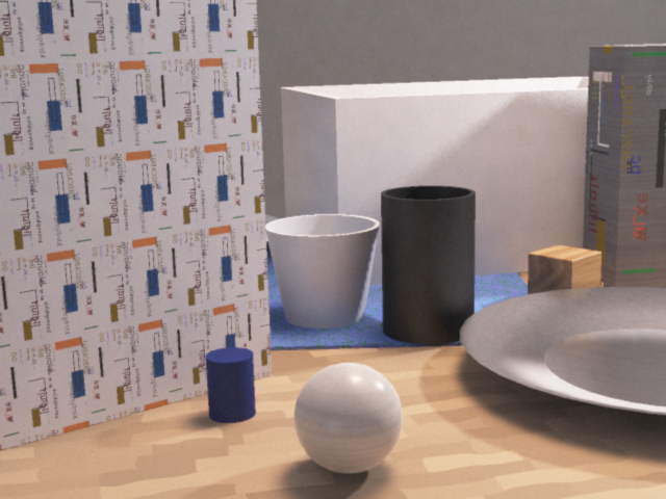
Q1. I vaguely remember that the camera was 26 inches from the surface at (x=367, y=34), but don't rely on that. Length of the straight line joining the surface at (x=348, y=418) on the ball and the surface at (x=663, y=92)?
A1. approximately 18.7 inches

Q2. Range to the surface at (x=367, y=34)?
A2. approximately 161.3 inches

